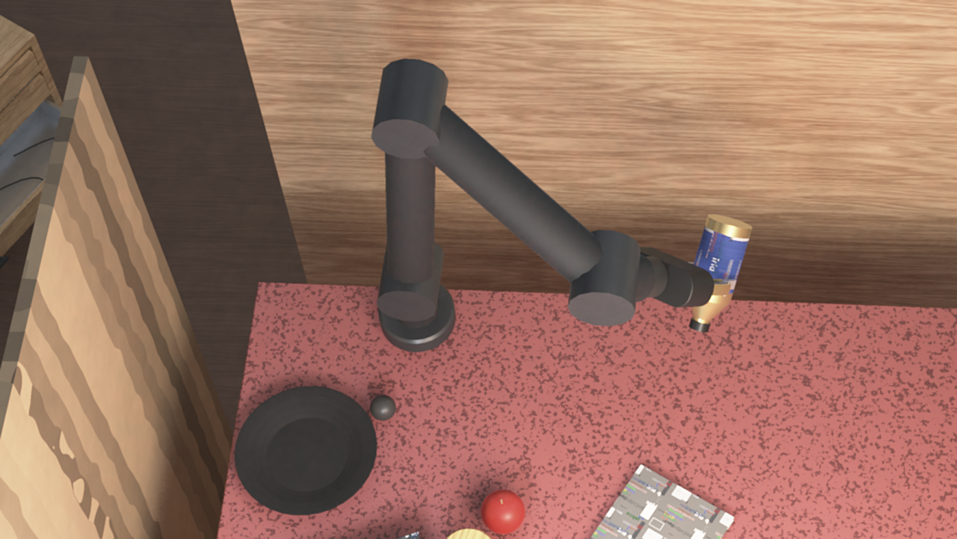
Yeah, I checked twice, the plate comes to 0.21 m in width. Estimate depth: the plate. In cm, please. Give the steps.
Real size = 21.0 cm (from the question)
Opposite edges: (237, 473), (373, 428)
Size in the image = √((373 − 237)² + (473 − 428)²) = 143 px
Focal length ≈ 1970 px
Depth = focal length × real size / size in the image = 1970 × 21.0 / 143 = 289.3 cm
